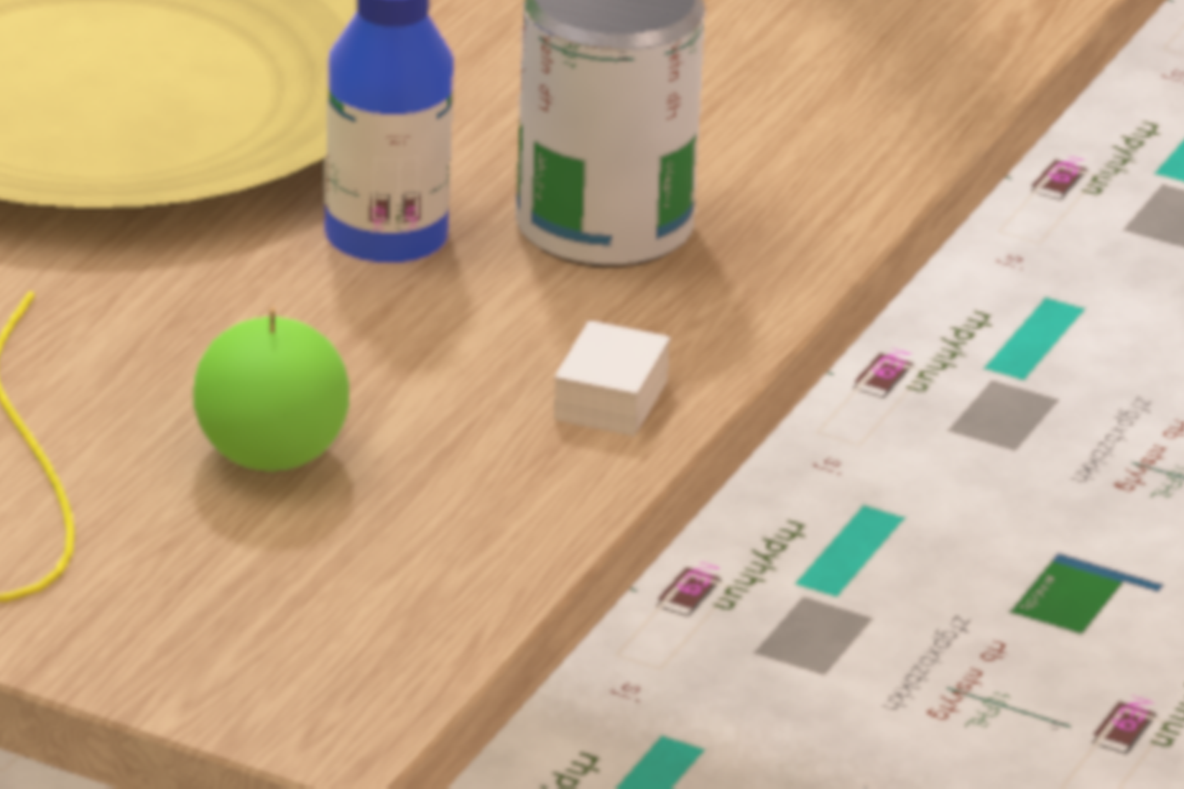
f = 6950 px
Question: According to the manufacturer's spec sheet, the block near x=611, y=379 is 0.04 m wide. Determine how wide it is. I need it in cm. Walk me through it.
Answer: Real size ~ 4.0 cm (as stated)
So the width is 4.0 cm.
